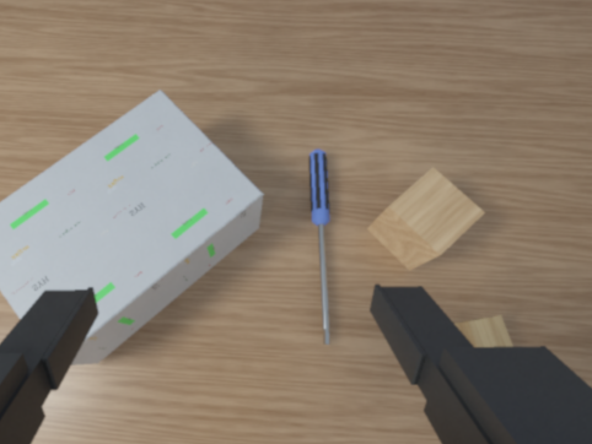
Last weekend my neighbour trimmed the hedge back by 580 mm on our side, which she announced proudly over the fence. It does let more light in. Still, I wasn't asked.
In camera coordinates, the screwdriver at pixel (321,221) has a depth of 260 mm.
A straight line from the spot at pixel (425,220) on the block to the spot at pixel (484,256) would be 74 mm long.
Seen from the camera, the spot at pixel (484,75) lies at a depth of 339 mm.
